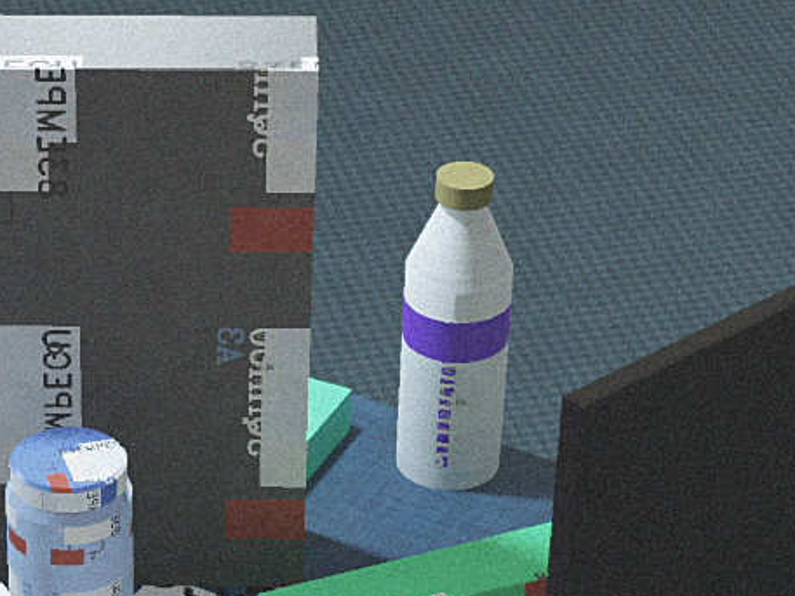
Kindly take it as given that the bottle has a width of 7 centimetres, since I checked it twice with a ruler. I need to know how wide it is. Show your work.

Actual size: about 7.0 cm (given)
Answer: 7.0 cm
